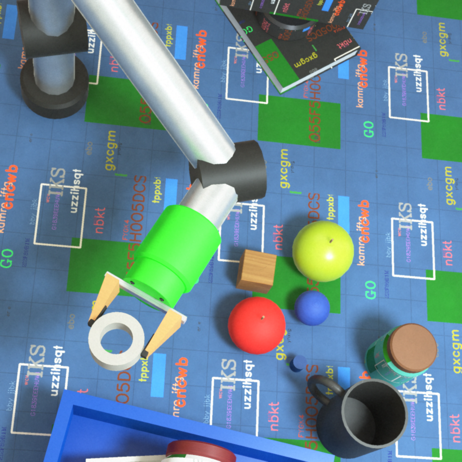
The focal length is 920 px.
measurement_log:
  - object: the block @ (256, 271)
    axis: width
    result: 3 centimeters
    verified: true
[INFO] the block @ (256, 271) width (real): 3 centimeters
